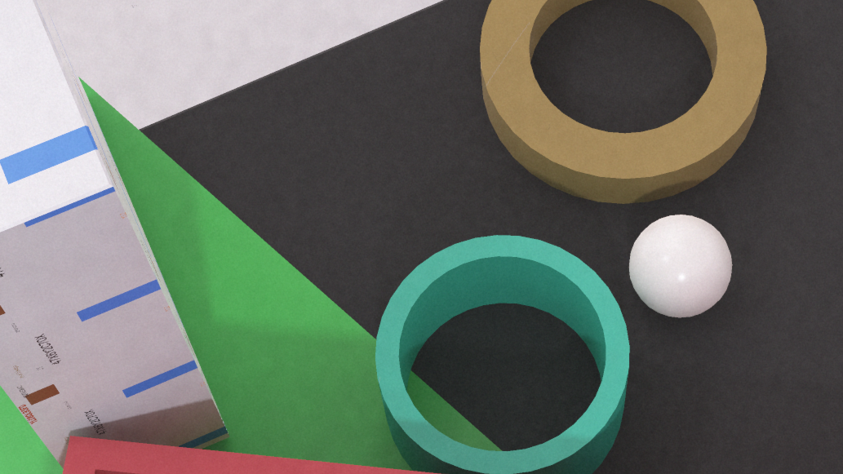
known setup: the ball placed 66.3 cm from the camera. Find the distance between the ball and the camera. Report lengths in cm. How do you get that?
Distance ~ 66.3 cm, as given
No estimate is needed, so the answer is 66.3 cm.
